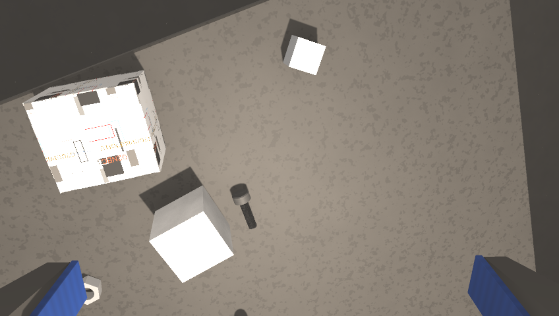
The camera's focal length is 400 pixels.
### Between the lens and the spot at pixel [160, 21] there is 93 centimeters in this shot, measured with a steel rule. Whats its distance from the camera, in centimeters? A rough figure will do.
93

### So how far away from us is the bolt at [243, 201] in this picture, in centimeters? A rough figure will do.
42

